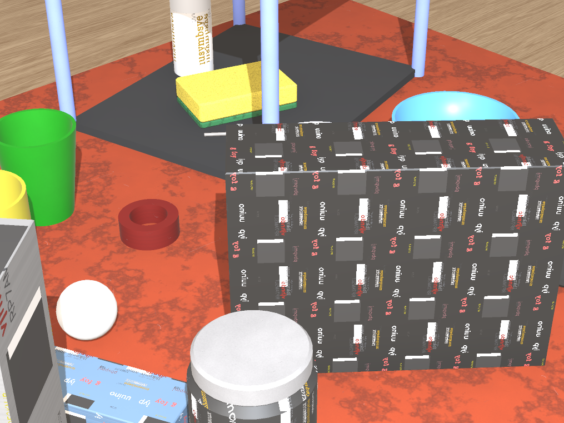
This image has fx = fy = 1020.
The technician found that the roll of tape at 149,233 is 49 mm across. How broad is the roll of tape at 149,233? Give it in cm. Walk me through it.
Real span = 4.9 cm, as given
So the width is 4.9 cm.
